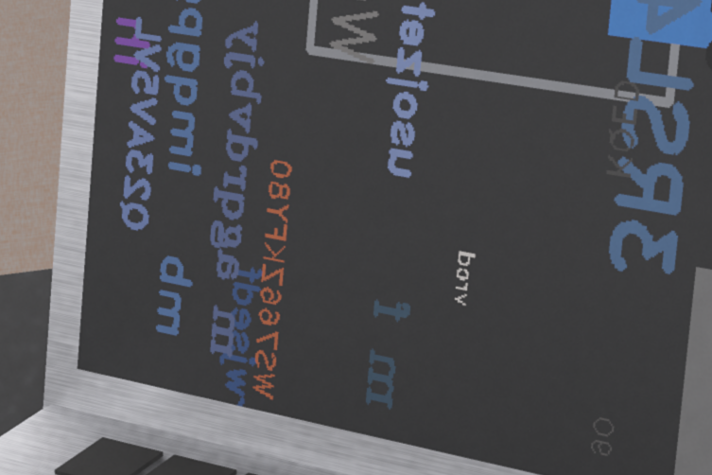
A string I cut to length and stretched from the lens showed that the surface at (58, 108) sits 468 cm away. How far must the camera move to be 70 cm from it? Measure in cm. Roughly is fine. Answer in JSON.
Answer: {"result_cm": 398}
